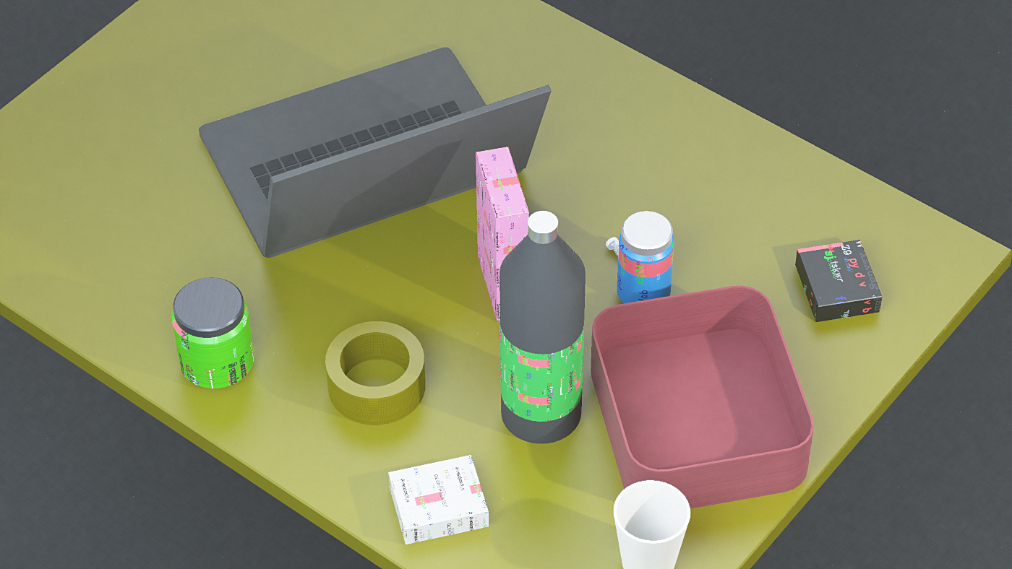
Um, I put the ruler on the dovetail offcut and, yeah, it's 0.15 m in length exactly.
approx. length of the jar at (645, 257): 0.1 m
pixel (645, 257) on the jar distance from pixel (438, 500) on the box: 0.36 m
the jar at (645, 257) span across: 0.06 m
